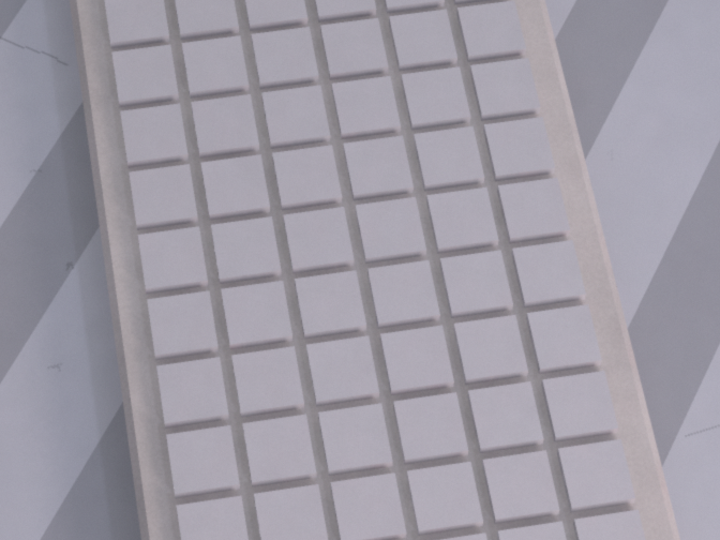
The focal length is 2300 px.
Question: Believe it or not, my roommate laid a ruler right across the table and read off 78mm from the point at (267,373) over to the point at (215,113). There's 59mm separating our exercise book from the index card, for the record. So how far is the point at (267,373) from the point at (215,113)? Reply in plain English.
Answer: The 3D distance between the point at (267,373) and the point at (215,113) comes to 78mm.

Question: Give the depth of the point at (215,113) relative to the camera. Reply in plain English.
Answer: The point at (215,113) is at a depth of 612mm.

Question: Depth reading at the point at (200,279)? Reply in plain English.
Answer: Relative to the camera, the point at (200,279) sits at a depth of 589mm.

